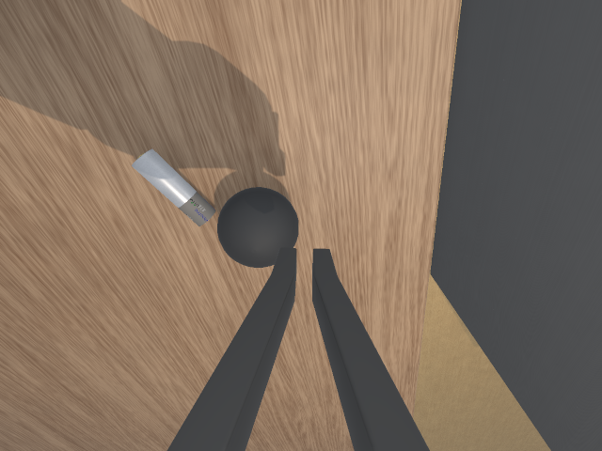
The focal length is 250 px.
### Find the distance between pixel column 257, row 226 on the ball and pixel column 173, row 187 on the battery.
approximately 8.4 cm

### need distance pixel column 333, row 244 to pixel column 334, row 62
approximately 16 cm

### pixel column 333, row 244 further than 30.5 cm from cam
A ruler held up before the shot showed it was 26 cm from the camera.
no

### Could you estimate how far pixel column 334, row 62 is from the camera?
approximately 17.9 cm

